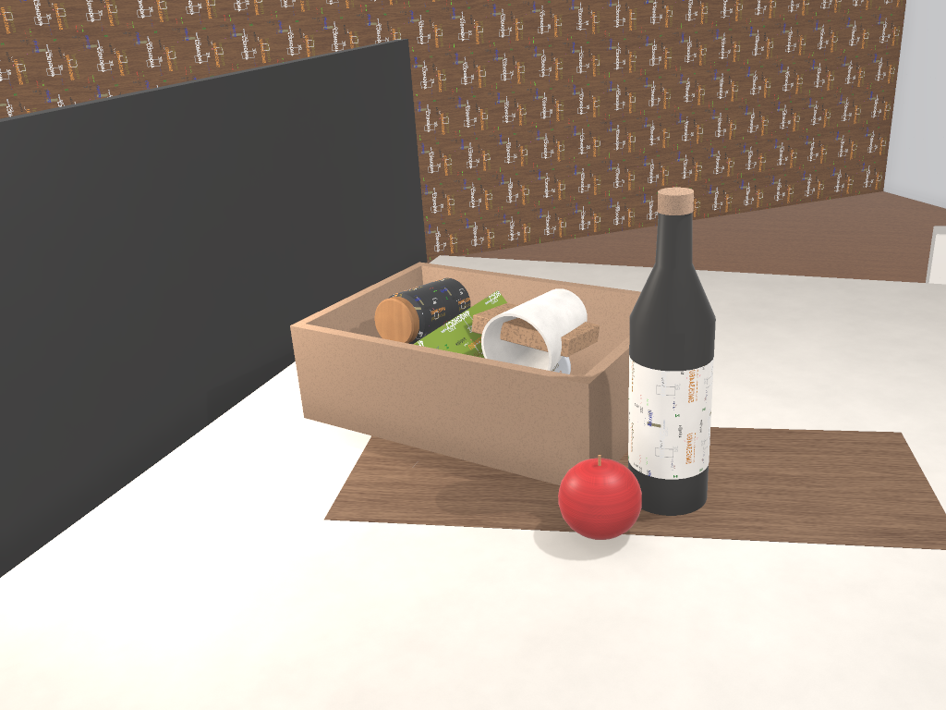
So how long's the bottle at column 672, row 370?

about 30.5 centimeters

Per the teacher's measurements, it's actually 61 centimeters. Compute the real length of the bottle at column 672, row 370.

61 centimeters

